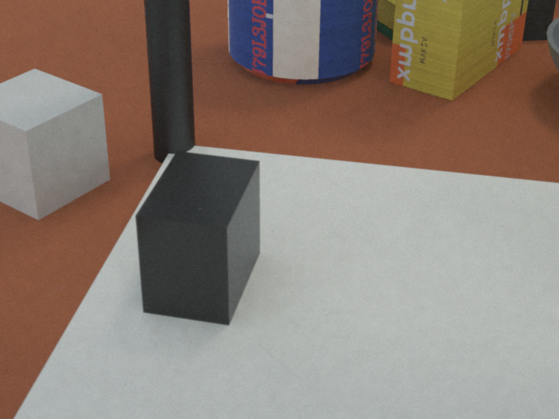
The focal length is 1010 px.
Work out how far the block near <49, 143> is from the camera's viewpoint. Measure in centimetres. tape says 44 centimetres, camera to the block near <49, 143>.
44 centimetres.
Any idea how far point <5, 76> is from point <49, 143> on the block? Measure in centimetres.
15.4 centimetres.
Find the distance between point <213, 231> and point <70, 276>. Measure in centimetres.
8.7 centimetres.
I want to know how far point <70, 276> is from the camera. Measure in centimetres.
41.5 centimetres.
